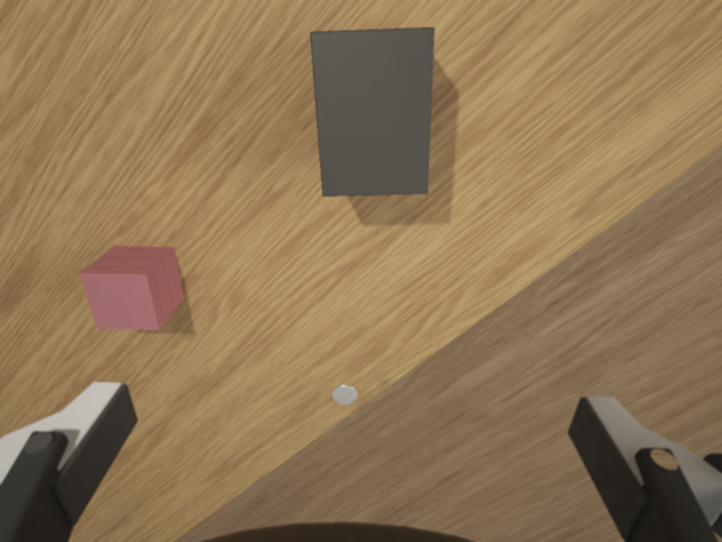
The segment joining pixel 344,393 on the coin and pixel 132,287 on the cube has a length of 20.9 centimeters.
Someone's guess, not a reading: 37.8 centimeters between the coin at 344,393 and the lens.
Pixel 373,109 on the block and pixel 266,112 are 10.5 centimeters apart.
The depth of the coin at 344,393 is 40.7 centimeters.
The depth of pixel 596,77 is 28.1 centimeters.
